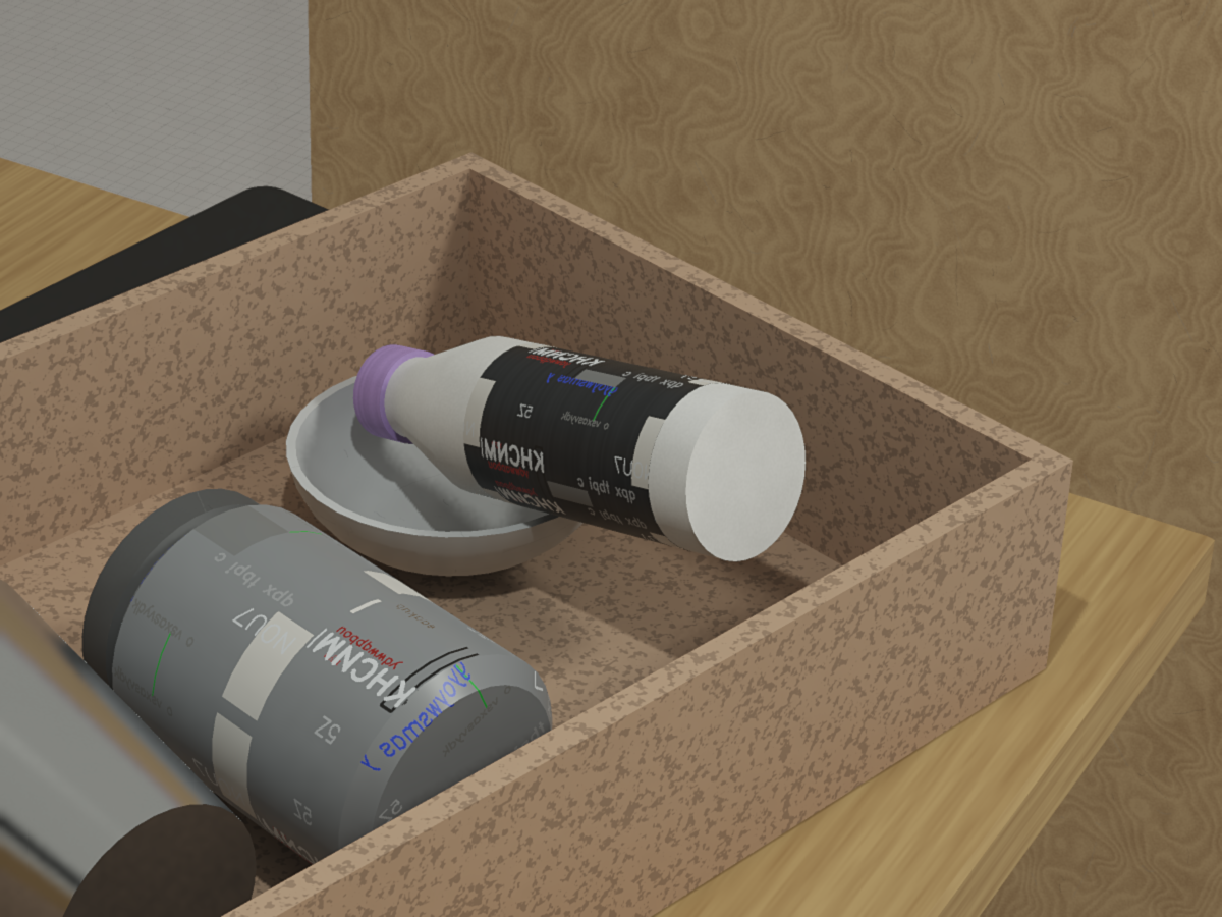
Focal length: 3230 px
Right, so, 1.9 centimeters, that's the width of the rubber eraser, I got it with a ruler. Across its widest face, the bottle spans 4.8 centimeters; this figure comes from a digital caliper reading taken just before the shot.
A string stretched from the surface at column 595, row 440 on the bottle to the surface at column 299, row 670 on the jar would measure 12.8 centimeters.
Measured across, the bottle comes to 4.8 centimeters.
